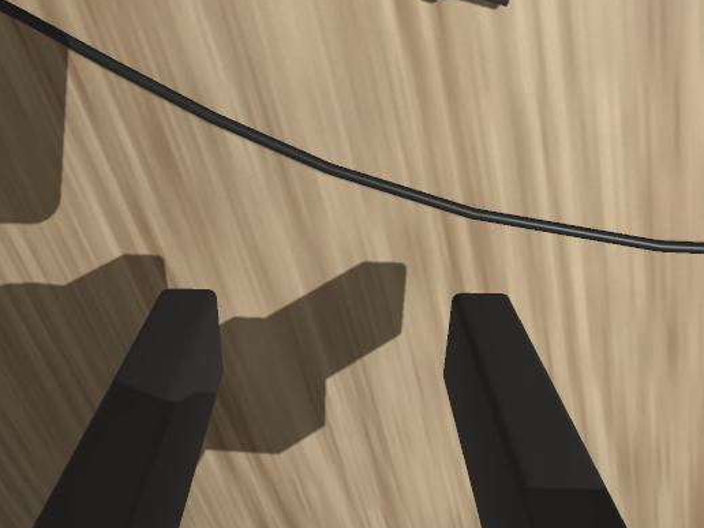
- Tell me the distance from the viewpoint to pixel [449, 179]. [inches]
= 6.4
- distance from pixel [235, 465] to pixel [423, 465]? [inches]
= 2.7
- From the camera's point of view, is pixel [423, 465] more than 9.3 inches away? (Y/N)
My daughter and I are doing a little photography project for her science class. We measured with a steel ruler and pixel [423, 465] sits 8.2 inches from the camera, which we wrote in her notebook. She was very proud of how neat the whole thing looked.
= N
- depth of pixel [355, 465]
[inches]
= 8.3
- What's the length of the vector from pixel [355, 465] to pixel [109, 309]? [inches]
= 3.9
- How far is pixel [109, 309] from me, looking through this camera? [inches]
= 7.5
